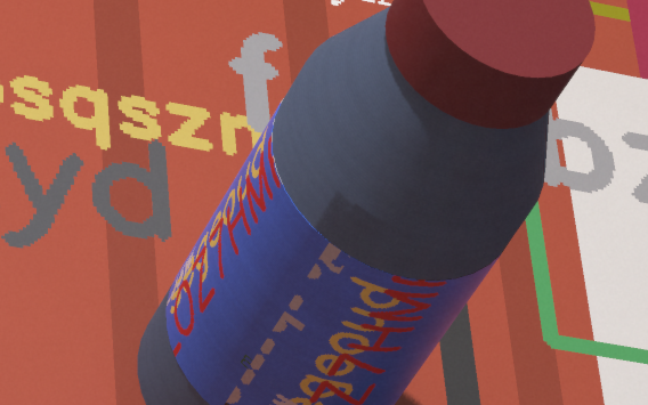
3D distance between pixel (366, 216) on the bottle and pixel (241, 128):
4.3 inches
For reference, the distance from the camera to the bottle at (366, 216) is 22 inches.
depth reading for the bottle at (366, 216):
22 inches
